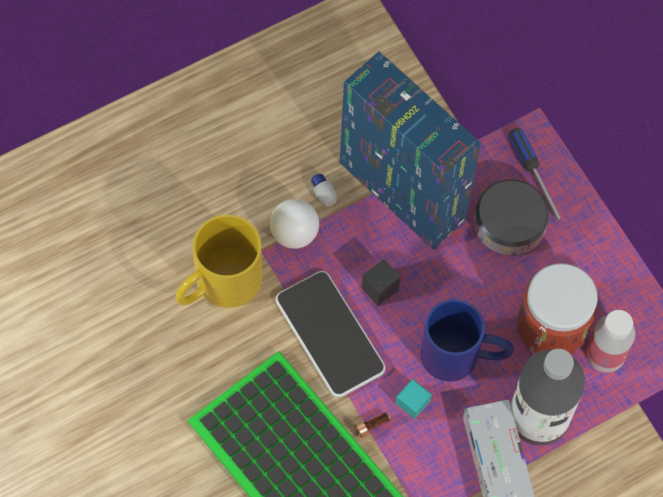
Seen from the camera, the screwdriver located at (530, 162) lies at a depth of 2.37 meters.
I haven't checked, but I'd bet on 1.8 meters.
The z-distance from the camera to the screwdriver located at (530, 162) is 2.37 meters.
